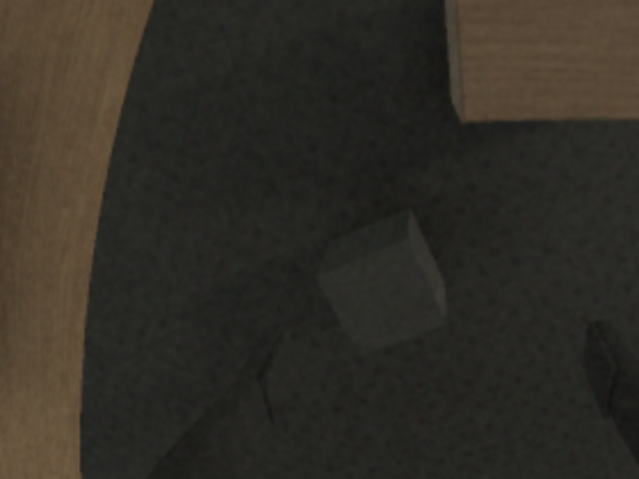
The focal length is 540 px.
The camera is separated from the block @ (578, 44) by 0.127 m.
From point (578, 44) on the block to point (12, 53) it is 1.212 m.
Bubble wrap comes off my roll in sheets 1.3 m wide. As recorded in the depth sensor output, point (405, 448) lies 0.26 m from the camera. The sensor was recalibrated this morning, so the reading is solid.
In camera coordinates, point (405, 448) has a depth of 0.26 m.
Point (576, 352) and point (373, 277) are 0.111 m apart.
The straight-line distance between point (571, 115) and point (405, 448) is 0.191 m.
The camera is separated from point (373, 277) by 0.189 m.
